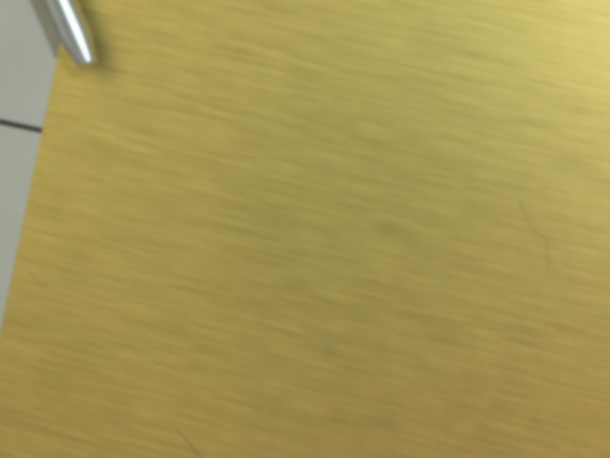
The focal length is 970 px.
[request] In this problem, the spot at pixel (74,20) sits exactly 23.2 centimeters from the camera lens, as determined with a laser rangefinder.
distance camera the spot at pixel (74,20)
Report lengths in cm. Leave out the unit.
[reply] 23.2
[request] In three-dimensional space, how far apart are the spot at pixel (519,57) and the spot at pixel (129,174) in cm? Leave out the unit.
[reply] 9.7
